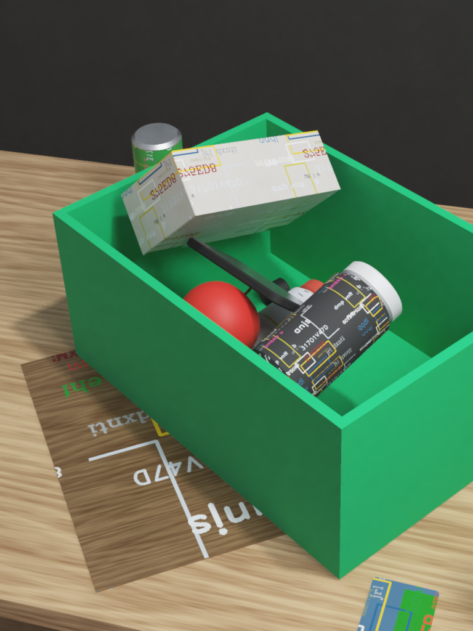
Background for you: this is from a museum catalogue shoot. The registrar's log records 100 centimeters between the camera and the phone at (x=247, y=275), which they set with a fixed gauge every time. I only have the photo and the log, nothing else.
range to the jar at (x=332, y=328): 94 centimeters
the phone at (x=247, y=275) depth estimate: 100 centimeters
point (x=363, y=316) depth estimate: 95 centimeters
